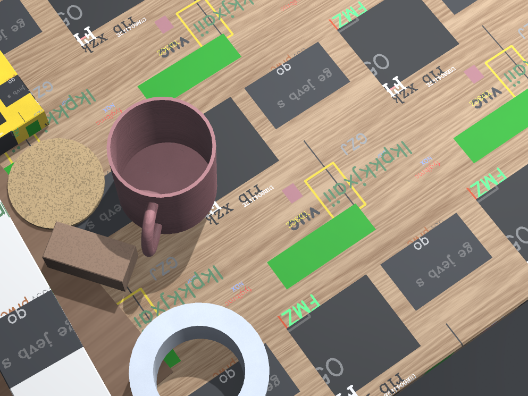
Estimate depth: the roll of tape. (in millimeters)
913
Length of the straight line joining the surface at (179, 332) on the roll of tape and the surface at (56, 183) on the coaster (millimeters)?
192
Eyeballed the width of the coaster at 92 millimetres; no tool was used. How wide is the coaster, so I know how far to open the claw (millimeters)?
89
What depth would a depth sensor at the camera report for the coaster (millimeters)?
997
